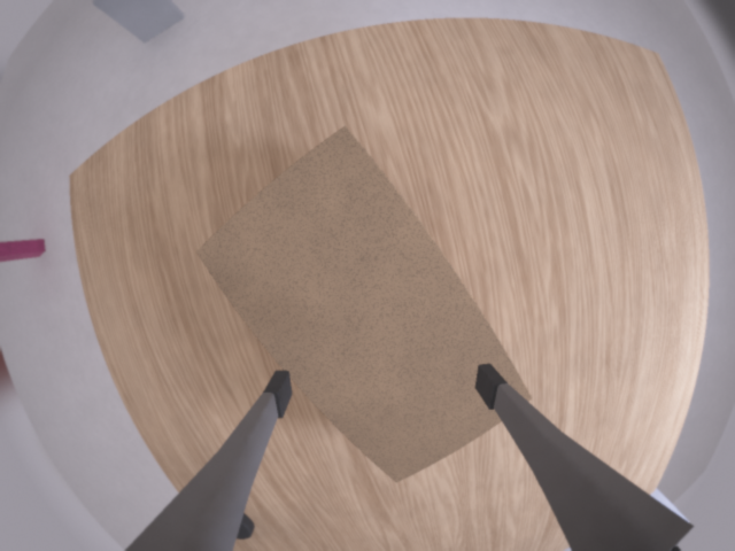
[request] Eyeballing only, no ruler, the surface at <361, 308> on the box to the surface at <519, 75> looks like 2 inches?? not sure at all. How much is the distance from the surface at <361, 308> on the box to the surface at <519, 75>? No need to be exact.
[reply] That's roughly 12 inches.
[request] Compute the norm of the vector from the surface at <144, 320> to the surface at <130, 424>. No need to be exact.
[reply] Estimated: 71 inches.
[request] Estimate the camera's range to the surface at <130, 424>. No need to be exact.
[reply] 48 inches, roughly.
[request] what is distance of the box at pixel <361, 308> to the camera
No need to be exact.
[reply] Estimated at 7 inches.
